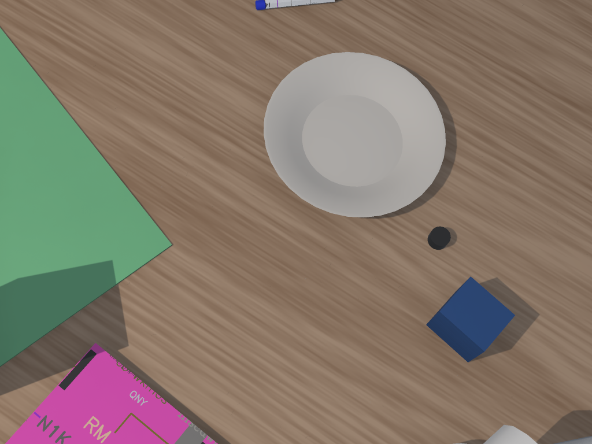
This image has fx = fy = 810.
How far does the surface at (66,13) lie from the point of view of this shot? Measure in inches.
About 31.7in
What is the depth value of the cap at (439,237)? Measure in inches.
About 29.2in
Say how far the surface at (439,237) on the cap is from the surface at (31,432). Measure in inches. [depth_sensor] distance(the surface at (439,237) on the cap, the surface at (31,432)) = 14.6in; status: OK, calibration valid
14.6in
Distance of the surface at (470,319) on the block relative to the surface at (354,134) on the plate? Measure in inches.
About 8.1in
